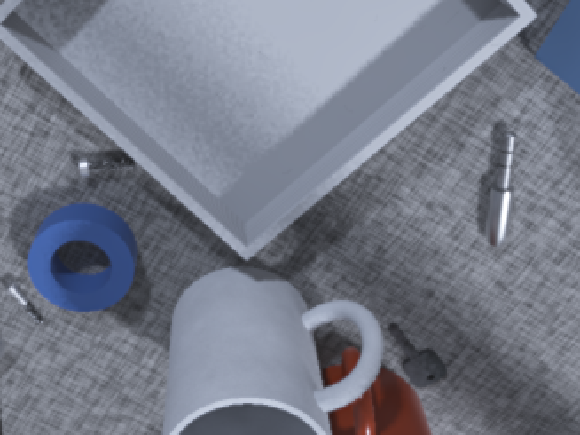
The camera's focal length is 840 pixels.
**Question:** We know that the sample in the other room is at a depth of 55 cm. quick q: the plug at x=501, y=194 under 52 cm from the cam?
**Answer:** Yes.

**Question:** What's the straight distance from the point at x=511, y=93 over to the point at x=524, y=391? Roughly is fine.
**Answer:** Approximately 18 cm.

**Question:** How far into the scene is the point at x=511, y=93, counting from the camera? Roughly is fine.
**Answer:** Approximately 42 cm.

